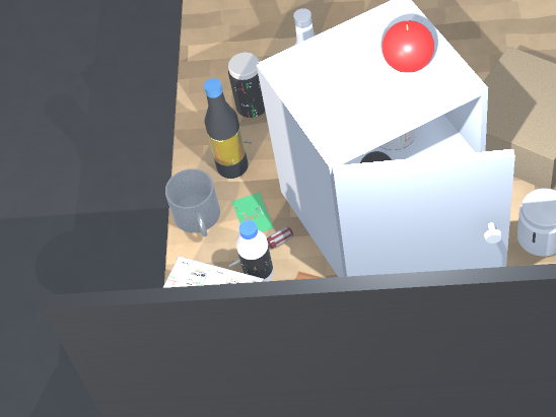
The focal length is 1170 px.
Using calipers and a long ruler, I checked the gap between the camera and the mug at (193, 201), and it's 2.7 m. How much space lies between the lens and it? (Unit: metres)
2.7 m
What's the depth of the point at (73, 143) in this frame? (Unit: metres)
3.87 m
